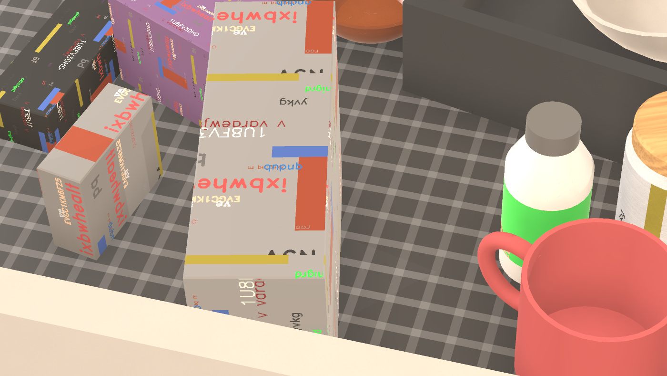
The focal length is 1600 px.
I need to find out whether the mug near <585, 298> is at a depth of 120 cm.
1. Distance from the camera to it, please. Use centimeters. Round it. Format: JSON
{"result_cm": 92}
